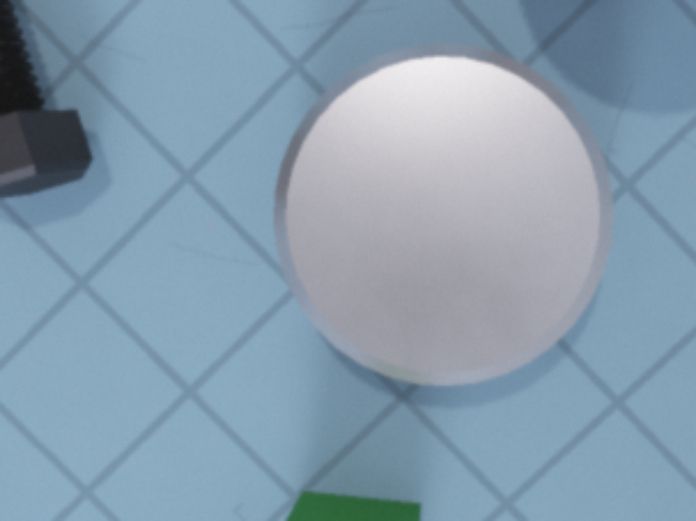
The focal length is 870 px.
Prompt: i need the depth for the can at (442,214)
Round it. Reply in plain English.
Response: In camera coordinates, the can at (442,214) has a depth of 8 inches.

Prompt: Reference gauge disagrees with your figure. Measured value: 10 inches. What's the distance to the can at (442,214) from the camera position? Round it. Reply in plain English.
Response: The z-distance from the camera to the can at (442,214) is 10 inches.

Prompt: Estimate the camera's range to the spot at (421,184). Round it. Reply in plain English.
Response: The camera is separated from the spot at (421,184) by 10 inches.

